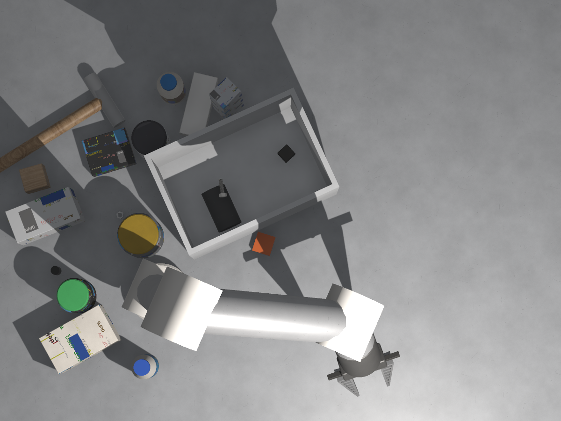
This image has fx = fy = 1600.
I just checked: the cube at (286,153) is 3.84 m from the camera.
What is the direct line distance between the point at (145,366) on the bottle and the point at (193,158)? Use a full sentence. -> Between the point at (145,366) on the bottle and the point at (193,158), the distance is 0.53 m.
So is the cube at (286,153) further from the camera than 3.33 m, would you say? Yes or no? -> Yes.
